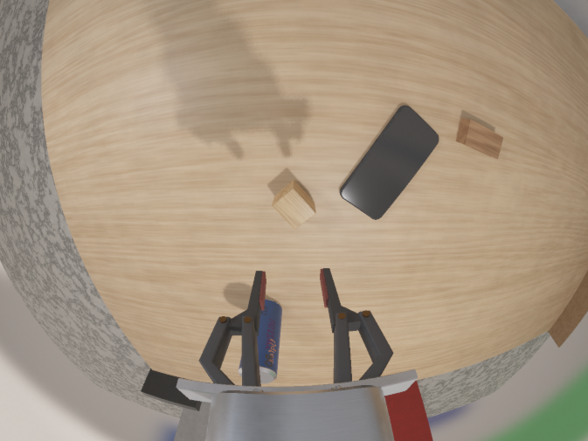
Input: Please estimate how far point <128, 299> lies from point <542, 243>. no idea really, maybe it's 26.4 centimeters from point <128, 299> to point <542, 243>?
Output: approx. 94.4 centimeters
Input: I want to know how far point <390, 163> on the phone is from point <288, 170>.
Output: approx. 12.4 centimeters
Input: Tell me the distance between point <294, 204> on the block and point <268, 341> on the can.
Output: approx. 19.2 centimeters
